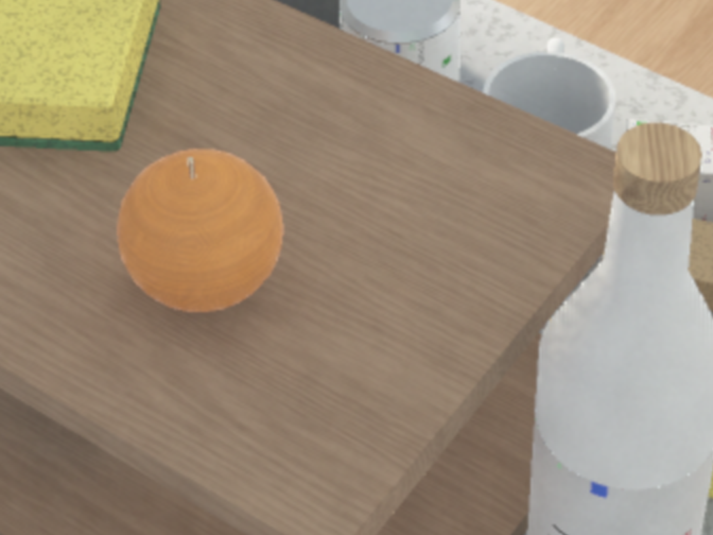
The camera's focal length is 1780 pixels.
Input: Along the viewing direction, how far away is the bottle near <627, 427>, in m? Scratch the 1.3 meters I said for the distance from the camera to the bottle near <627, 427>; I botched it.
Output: 0.68
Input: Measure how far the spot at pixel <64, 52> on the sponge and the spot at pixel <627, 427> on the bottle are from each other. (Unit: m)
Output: 0.32
